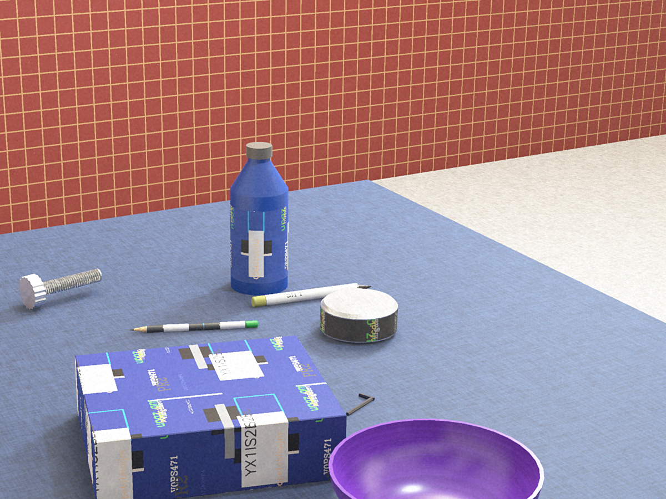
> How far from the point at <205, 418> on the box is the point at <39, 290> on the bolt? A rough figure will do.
44 cm
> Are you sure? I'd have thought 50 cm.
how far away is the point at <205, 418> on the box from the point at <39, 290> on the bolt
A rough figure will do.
About 44 cm.
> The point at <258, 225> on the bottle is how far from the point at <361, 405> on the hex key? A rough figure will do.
My estimate is 33 cm.
